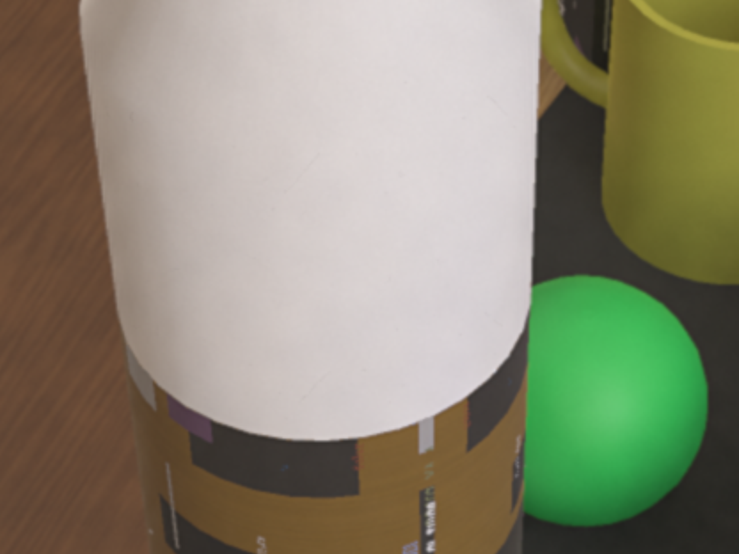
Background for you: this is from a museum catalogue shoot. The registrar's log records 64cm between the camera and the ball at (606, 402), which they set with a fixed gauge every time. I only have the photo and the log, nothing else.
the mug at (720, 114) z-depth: 70.2cm
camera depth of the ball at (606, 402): 64cm
